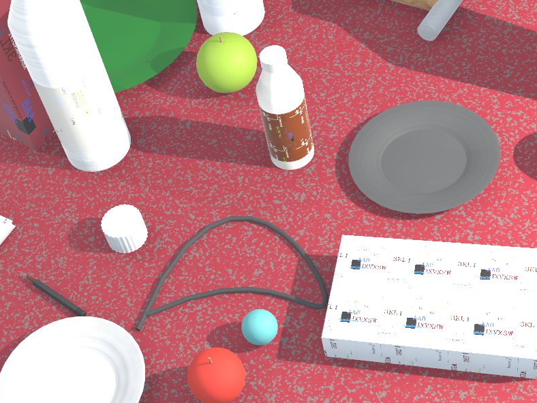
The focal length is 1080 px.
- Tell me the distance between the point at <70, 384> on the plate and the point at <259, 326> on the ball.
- 22.6 cm.
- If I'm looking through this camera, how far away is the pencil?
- 128.7 cm.
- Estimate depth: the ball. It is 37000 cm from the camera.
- It looks closer to 116.5 cm, so I'd double-check that 37000 cm.
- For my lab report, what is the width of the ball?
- 3.9 cm.
